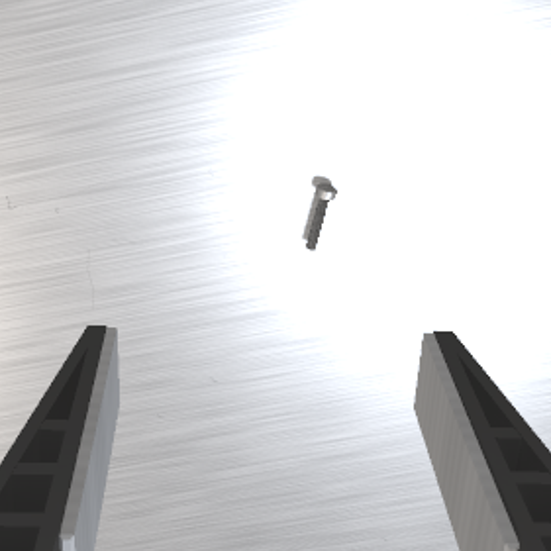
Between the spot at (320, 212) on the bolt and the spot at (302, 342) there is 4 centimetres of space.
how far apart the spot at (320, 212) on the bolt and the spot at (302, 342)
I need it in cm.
4 centimetres.

